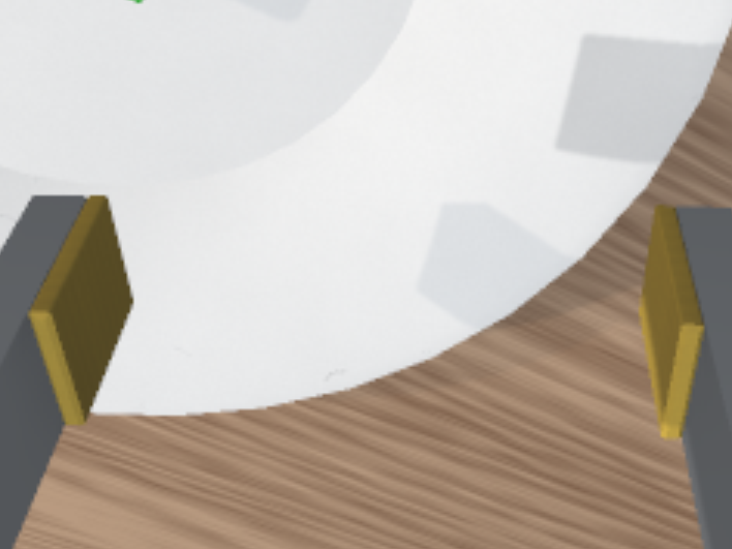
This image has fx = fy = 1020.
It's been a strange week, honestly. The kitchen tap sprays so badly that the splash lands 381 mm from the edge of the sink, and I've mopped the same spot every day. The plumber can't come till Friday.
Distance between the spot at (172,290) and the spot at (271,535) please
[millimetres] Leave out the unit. 81
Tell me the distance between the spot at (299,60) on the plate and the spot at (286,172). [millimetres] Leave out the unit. 19
